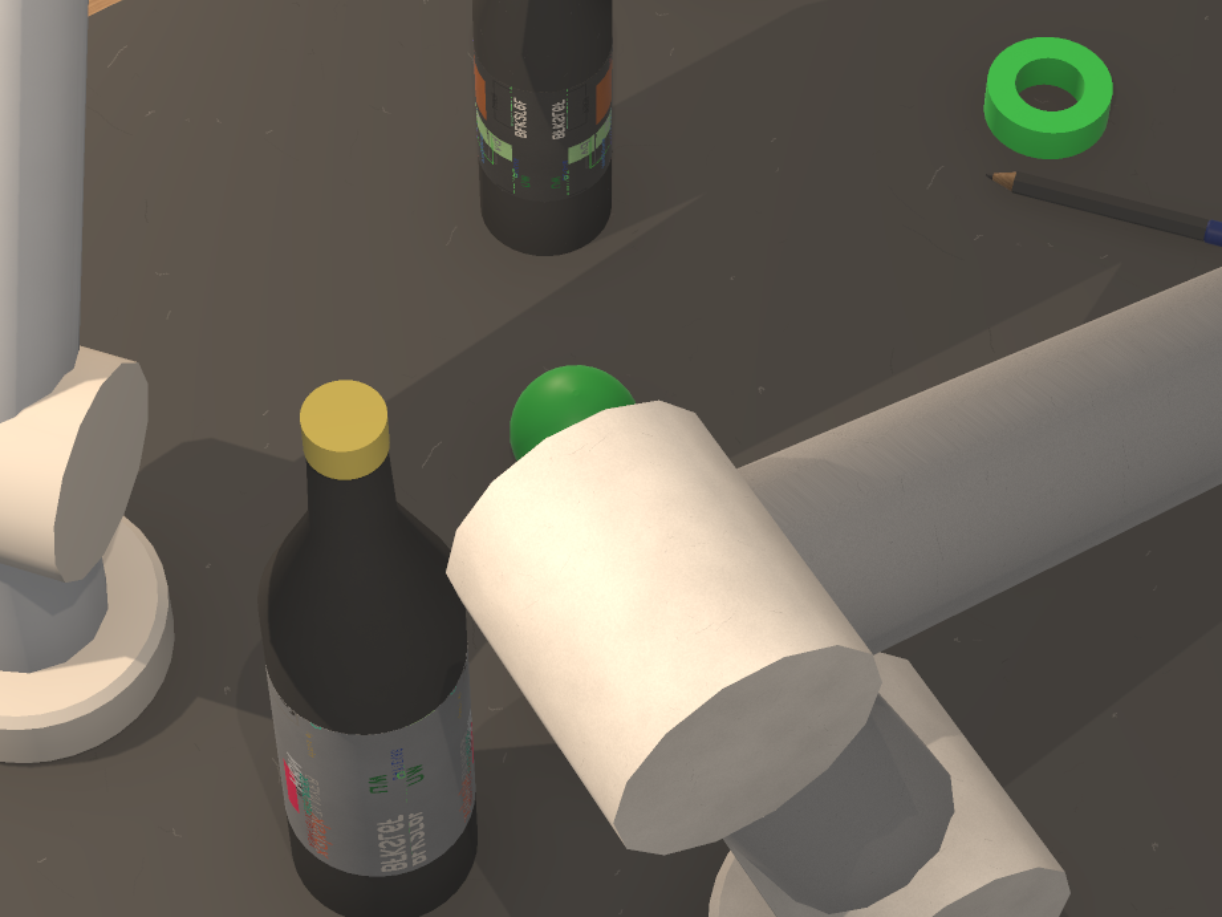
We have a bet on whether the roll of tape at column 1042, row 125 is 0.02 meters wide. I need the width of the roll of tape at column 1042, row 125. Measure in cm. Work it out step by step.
Distance ≈ 173.4 cm
Edge pixels: (985, 87), (1108, 108)
Span in pixels = √((1108 − 985)² + (108 − 87)²) = 125 px
Focal length ≈ 3780 px
Real span = distance × span in pixels / focal length = 173.4 × 125 / 3780 = 5.7 cm
